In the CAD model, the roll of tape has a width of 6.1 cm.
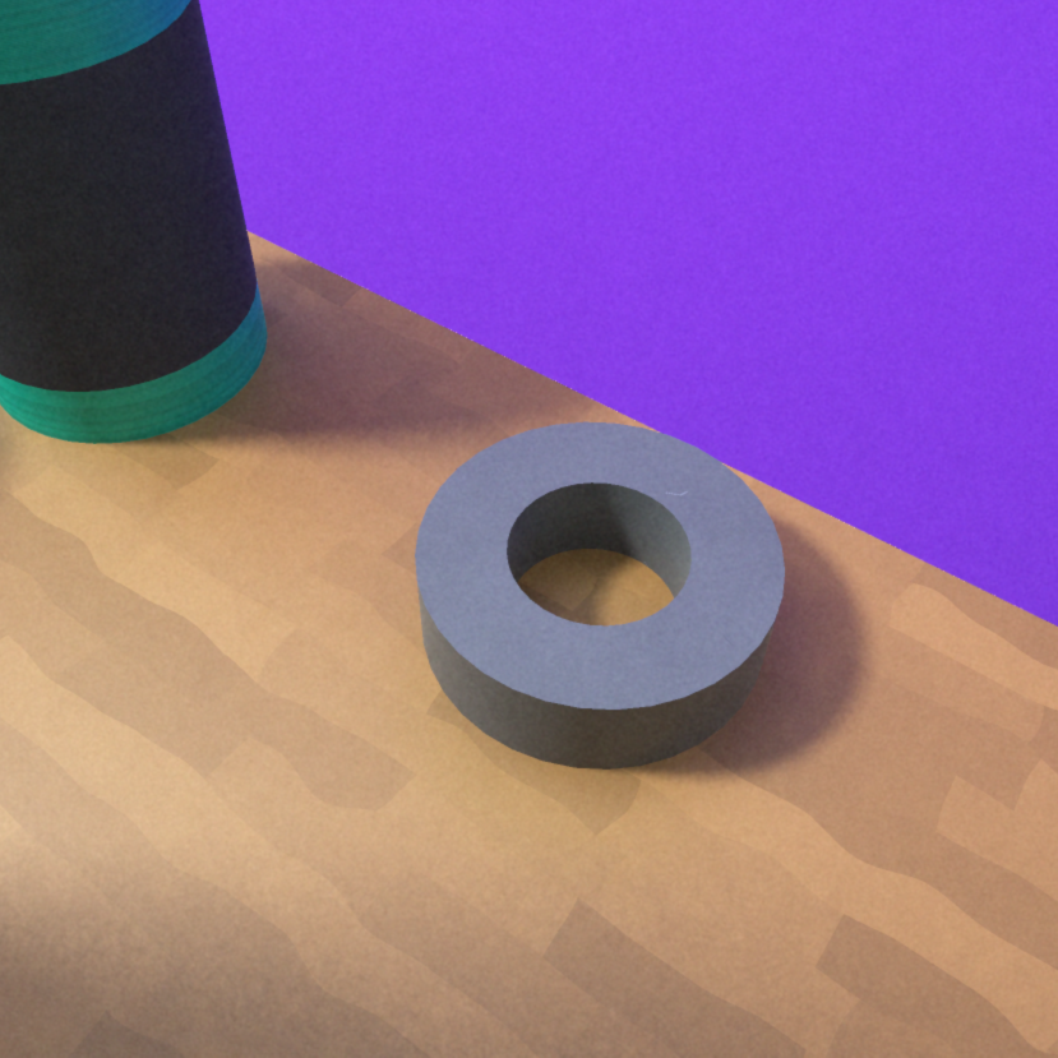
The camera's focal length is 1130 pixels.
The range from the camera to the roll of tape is 18 cm.
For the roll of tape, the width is 6.1 cm.
